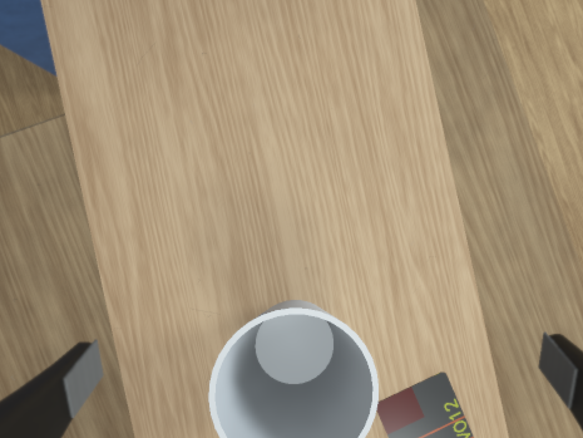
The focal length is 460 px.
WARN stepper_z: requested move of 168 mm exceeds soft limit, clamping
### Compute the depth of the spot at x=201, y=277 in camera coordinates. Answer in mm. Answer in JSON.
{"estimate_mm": 312}

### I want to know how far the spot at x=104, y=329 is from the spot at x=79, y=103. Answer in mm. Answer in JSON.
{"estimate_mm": 149}

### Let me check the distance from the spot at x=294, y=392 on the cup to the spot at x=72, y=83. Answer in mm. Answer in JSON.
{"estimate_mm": 248}

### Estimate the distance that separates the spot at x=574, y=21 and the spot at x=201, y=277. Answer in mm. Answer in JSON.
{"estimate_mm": 1229}

